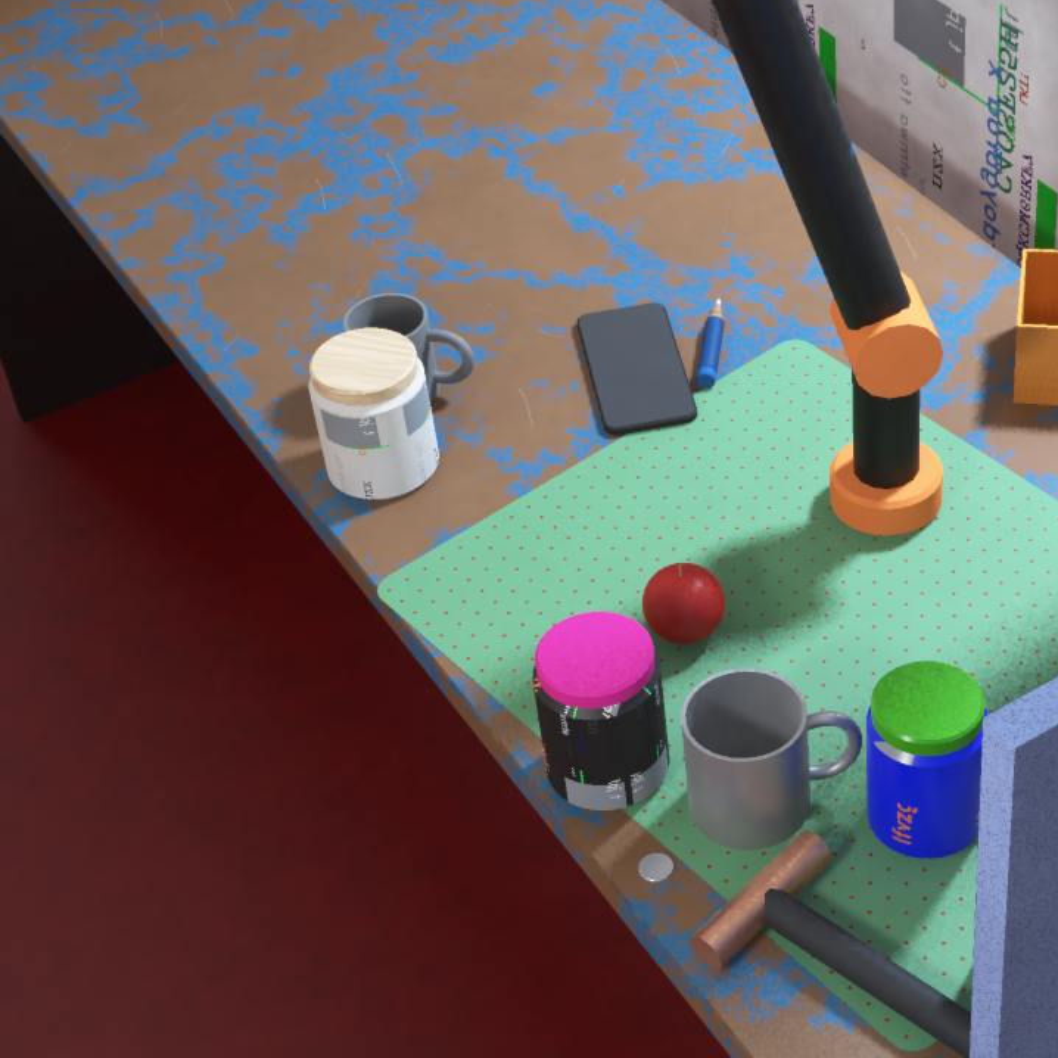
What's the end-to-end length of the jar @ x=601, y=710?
~0.13 m.

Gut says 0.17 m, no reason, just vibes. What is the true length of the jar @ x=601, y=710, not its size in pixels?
~0.13 m.

